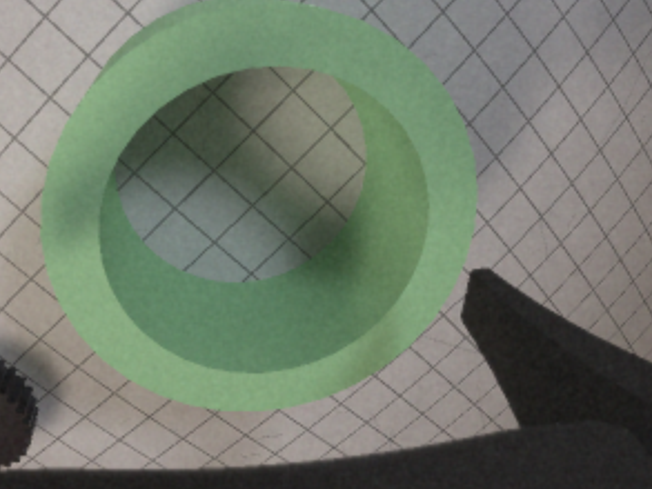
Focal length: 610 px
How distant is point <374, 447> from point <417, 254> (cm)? 12.2 centimetres
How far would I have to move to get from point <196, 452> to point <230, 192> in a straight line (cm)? 10.7 centimetres
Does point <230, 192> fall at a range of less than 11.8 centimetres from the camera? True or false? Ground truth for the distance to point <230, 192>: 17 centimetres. false
